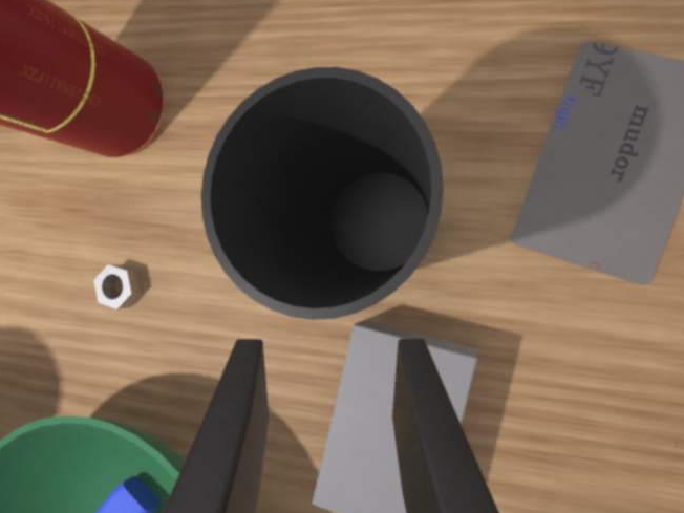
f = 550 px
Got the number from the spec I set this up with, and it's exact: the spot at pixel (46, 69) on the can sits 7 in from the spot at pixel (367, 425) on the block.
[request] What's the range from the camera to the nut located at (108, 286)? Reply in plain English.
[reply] That's 11 in.
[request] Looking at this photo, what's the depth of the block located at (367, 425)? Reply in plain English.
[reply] The depth is 8 in.
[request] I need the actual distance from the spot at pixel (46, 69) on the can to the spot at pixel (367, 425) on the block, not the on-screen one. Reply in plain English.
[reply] It's 7 in.
